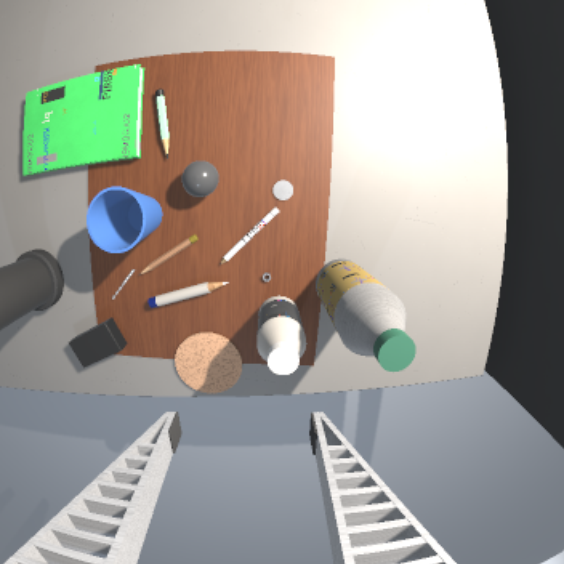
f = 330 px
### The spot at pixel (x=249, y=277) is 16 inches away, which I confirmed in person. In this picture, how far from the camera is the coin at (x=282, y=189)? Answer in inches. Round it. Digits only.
15

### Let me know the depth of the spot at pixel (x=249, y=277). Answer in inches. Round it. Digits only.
16

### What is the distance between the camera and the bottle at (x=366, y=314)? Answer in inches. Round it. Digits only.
10

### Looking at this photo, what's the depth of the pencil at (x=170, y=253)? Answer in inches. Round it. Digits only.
15

